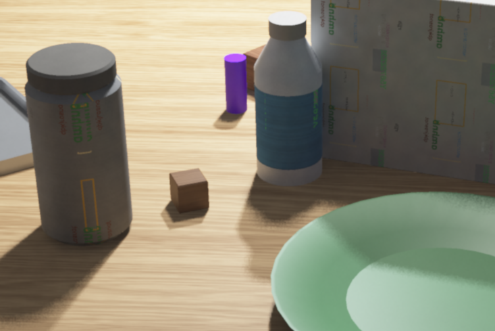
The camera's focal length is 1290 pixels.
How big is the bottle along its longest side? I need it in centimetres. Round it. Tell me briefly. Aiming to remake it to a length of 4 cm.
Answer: Around 14 cm long.
